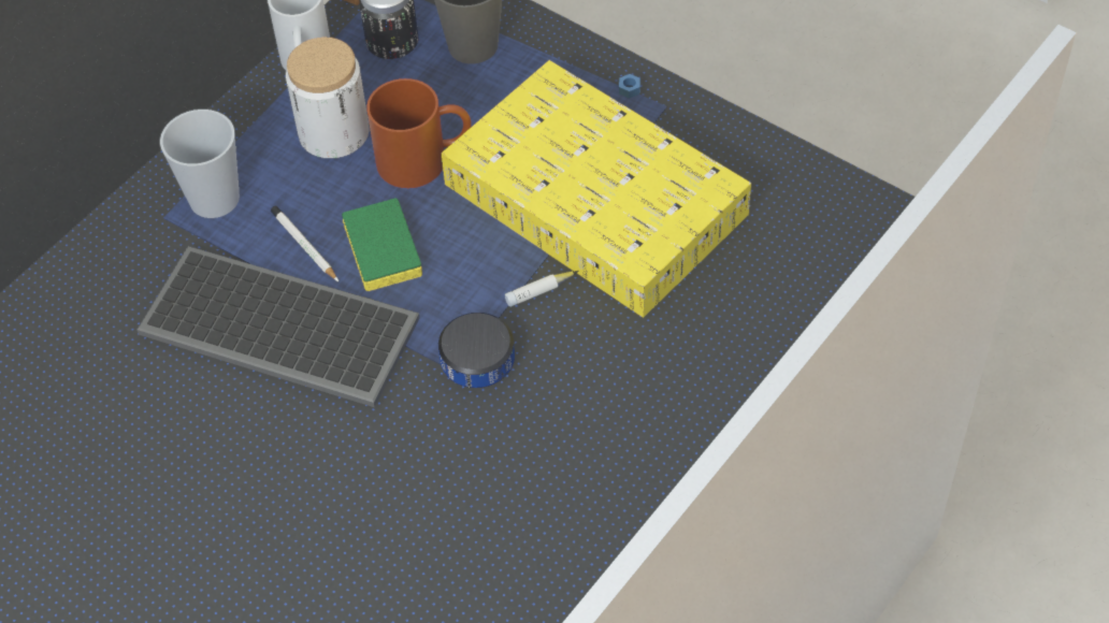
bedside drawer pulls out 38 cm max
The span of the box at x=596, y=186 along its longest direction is 32 cm.
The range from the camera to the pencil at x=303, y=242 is 221 cm.
